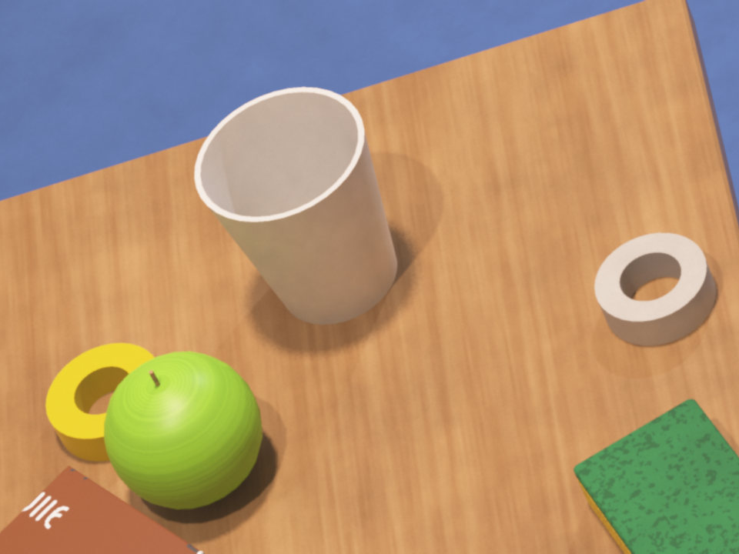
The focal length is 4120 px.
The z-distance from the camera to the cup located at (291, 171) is 2.14 m.
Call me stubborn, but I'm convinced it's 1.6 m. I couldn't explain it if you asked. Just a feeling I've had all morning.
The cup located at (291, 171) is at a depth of 2.14 m.
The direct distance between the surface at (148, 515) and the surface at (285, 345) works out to 0.12 m.
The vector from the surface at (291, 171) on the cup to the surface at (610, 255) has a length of 0.18 m.
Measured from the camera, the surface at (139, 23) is 3.7 m away.
